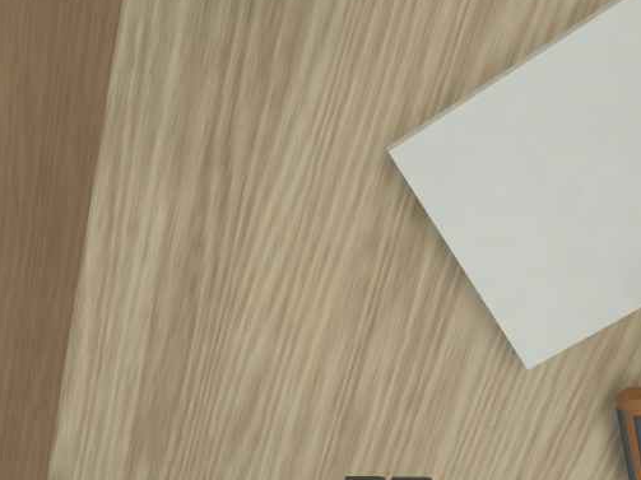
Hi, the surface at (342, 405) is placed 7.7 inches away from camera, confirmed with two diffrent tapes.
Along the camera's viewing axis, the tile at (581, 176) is 6.5 inches out.
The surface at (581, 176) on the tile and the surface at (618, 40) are 1.4 inches apart.
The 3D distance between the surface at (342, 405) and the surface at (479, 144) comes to 3.7 inches.
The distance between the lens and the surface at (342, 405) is 7.7 inches.
